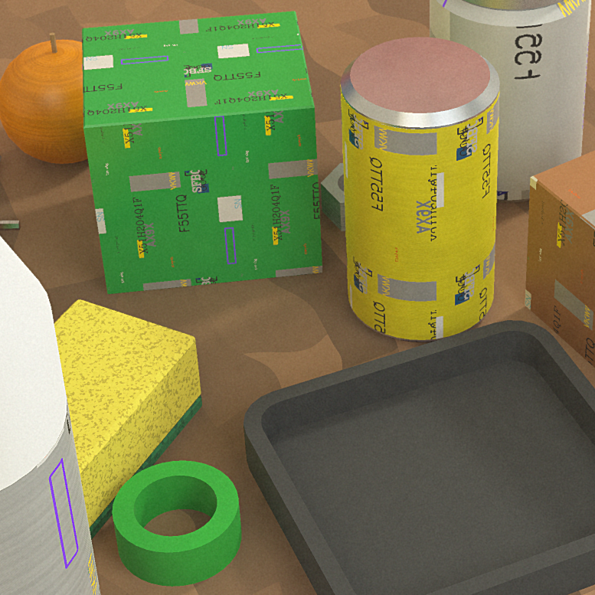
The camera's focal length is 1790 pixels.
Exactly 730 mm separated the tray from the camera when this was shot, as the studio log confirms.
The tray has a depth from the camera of 730 mm.
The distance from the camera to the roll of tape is 675 mm.
